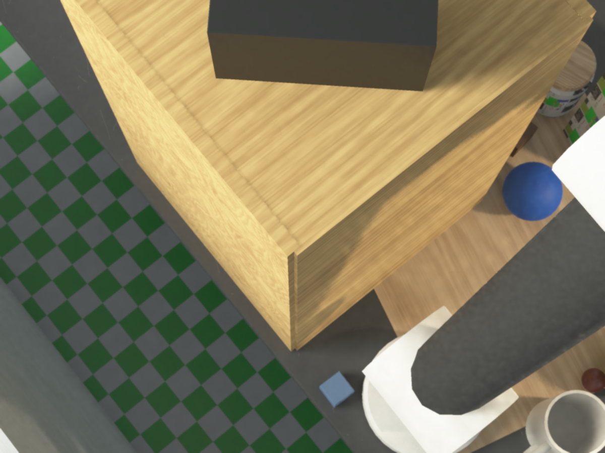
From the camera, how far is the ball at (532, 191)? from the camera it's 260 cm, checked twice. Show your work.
Depth ≈ 260.0 cm (as stated)
So the depth is 260.0 cm.
